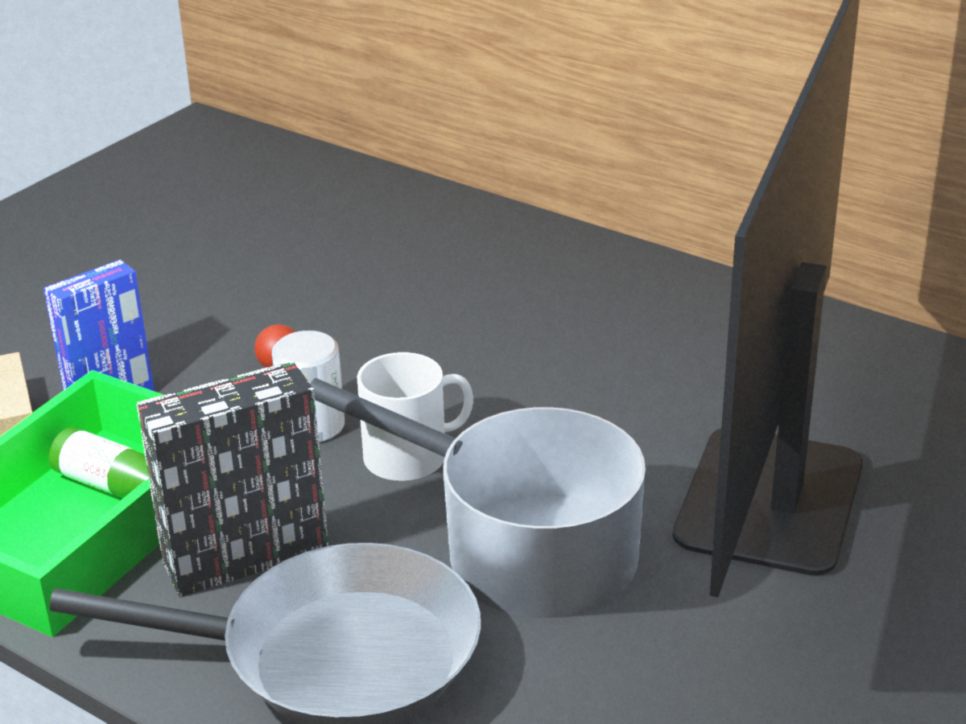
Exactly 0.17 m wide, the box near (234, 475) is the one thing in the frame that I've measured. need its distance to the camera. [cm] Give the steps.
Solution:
True size = 17.0 cm (as stated)
Endpoints: (153, 501), (319, 456)
Apparent size = sqrt((319 - 153)^2 + (501 - 456)^2) = 172 px
Focal length ≈ 1660 px
Distance = focal length * true size / apparent size = 1660 * 17.0 / 172 = 164.1 cm
